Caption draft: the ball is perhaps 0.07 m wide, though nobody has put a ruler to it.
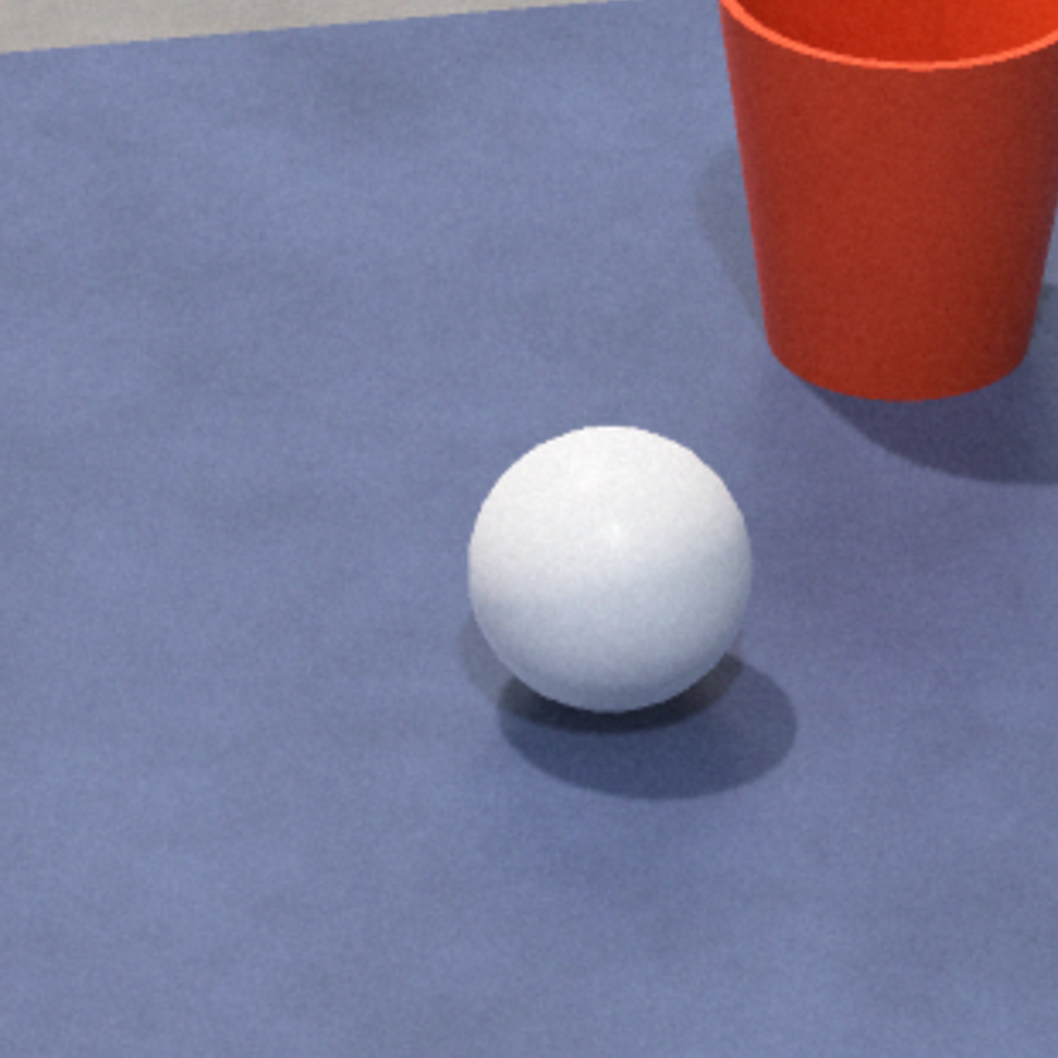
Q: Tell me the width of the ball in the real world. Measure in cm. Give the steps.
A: Depth ~ 158.5 cm
Endpoints: (469, 569), (749, 569)
Apparent size = 749 - 469 = 280 px
Focal length ~ 7990 px
Real size = depth * apparent size / focal length = 158.5 * 280 / 7990 = 5.6 cm
